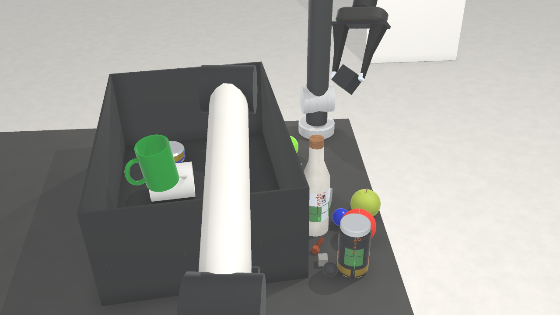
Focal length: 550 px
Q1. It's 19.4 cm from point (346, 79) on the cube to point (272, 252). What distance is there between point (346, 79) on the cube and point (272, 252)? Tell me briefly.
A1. 19.4 cm, as you mentioned.

